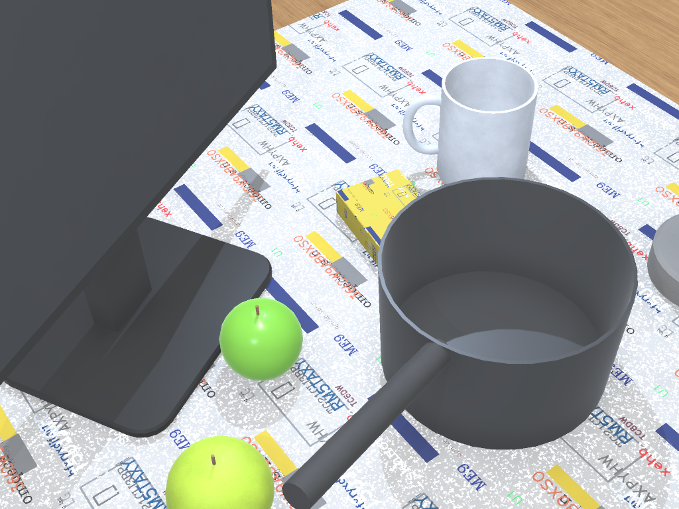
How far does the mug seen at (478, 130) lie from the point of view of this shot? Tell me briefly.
I'd estimate 36 inches.
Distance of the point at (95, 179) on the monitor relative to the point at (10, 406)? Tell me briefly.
The distance is about 9 inches.
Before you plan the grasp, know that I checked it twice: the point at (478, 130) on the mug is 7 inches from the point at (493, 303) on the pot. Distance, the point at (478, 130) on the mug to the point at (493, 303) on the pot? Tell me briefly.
It comes to 7 inches.
